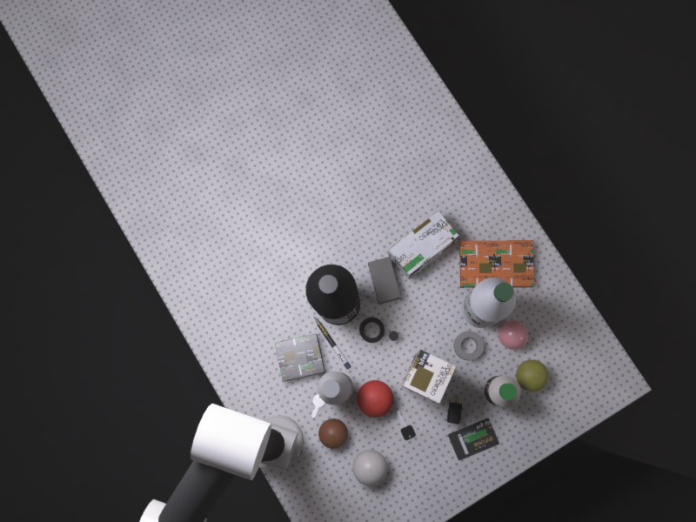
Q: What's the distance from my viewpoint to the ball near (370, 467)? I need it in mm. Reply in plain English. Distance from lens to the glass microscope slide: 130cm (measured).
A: 1466mm from the camera.
